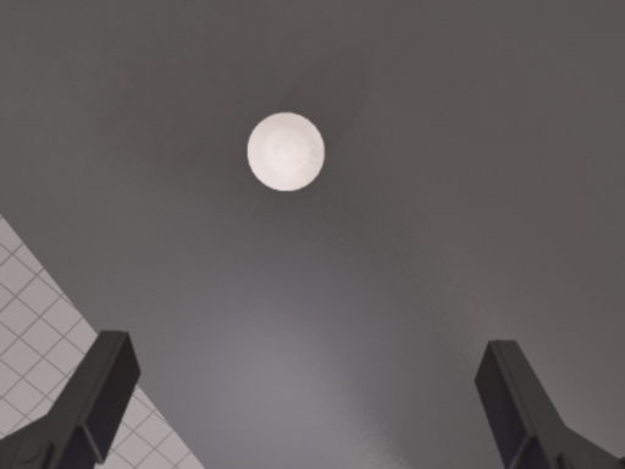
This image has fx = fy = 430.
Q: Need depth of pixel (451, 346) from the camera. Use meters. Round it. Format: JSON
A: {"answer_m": 0.27}
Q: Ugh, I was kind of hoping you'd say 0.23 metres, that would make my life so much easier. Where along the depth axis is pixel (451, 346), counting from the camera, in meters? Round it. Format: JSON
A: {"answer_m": 0.27}
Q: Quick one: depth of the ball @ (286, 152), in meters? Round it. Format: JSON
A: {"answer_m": 0.21}
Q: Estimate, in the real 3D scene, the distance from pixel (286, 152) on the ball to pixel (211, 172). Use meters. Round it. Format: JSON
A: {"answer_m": 0.06}
